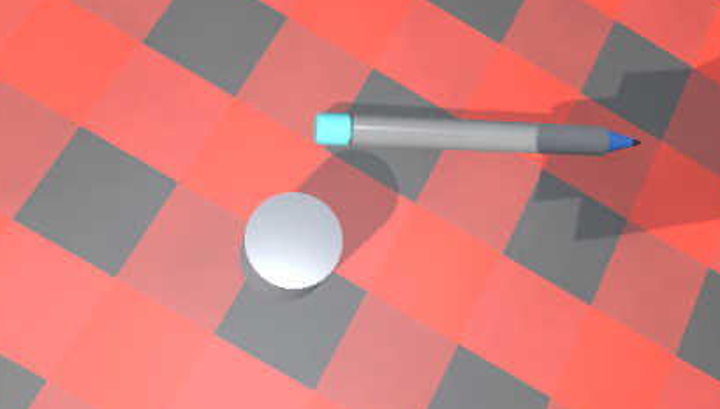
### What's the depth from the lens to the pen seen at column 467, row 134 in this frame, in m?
~0.232 m

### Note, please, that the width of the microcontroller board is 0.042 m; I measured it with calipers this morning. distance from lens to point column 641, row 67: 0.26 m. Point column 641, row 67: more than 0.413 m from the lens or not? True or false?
false

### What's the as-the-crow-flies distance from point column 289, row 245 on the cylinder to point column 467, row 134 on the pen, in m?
~0.064 m

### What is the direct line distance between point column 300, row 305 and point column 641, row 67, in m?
~0.132 m

